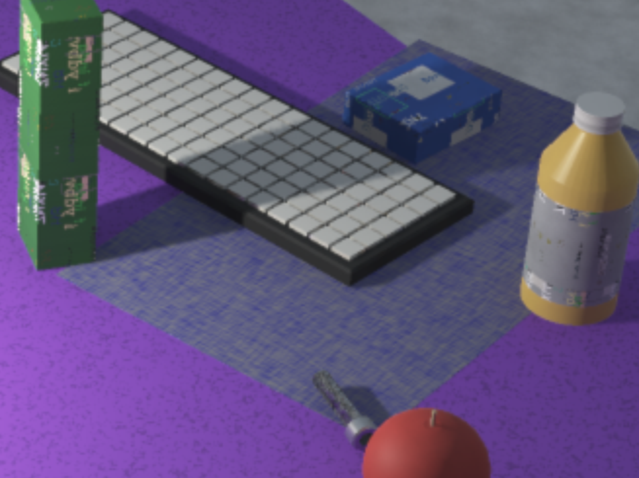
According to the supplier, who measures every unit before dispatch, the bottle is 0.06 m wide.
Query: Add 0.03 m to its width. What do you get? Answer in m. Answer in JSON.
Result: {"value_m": 0.09}
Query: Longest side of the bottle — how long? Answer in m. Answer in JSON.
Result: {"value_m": 0.15}
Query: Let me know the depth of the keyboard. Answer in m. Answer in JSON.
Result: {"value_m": 1.7}
